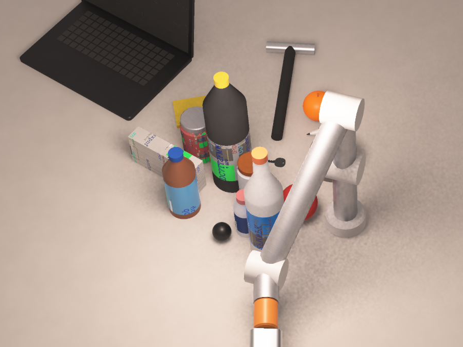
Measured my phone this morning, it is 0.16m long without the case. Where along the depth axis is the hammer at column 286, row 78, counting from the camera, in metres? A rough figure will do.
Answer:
around 3m
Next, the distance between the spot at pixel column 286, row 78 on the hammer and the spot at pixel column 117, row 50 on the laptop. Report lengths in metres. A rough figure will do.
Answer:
around 0.4m
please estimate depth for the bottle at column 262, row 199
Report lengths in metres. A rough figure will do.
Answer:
around 2.6m
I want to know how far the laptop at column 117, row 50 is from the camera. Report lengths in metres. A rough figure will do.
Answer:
around 3.1m
